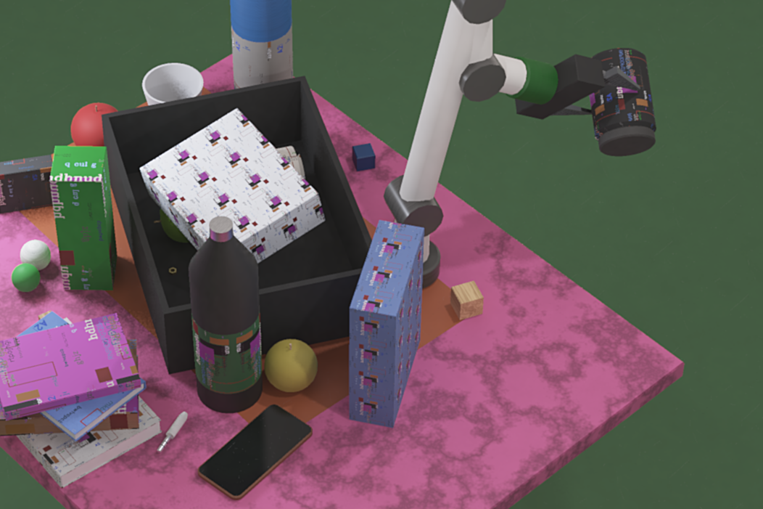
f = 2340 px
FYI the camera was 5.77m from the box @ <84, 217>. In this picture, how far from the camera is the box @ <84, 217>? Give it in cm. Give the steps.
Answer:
Depth = 577.0 cm (given)
Answer: 577.0 cm
